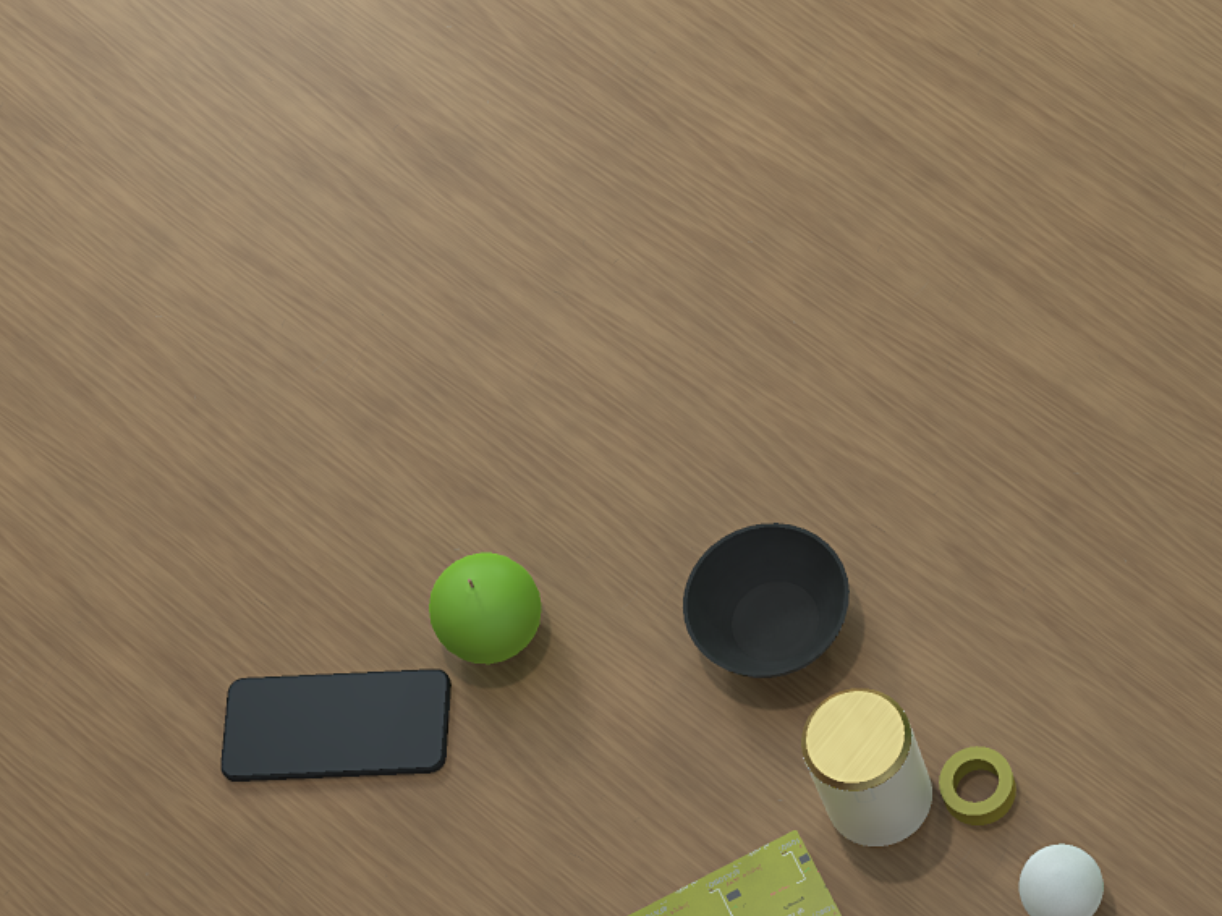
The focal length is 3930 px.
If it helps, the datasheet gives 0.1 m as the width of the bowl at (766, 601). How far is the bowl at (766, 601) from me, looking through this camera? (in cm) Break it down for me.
Actual size ≈ 10.0 cm (as stated)
Edge pixels: (683, 600), (848, 600)
Size in the image = 848 - 683 = 165 px
Distance = focal length × actual size / size in the image = 3930 × 10.0 / 165 = 238.2 cm
